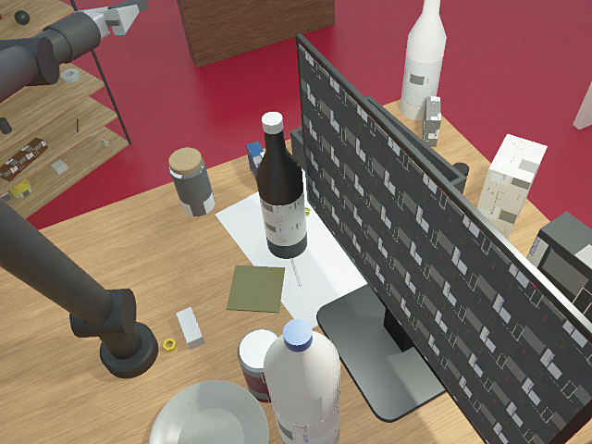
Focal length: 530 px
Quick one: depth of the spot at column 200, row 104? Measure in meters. Looks like 2.409 meters.
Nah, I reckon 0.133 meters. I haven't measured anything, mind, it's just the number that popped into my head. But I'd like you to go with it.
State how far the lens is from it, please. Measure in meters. Maybe 2.409 meters.
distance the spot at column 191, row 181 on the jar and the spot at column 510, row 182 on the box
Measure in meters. Around 0.552 meters.
